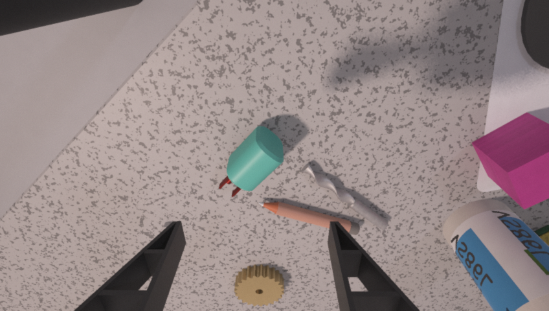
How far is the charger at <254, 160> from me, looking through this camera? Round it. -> 8in
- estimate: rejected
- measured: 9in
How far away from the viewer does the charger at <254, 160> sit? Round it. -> 9in
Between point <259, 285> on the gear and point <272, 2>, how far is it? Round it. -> 12in
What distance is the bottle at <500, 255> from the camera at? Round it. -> 10in
